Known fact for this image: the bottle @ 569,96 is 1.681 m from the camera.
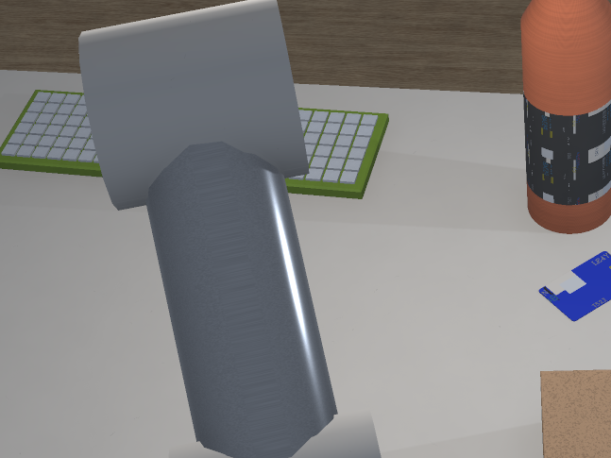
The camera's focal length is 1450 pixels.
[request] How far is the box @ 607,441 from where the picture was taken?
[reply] 1.485 m
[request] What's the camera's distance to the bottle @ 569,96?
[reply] 1.681 m
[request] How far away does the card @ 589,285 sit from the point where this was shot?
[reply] 1.764 m
